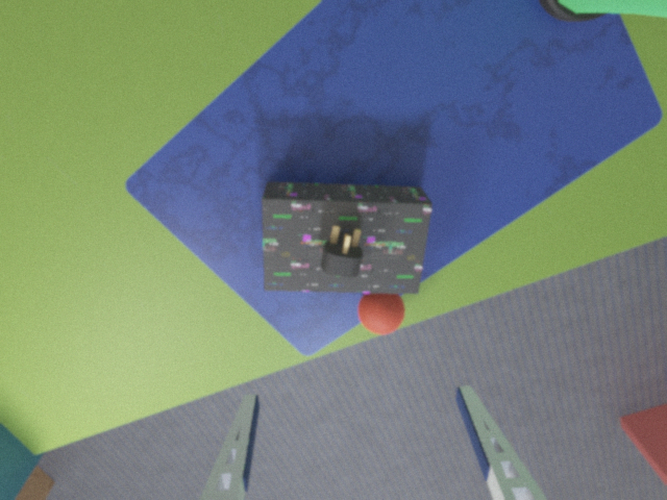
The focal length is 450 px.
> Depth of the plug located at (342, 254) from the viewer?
approx. 43.5 cm
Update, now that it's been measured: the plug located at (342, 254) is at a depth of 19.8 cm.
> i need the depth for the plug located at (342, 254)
19.8 cm
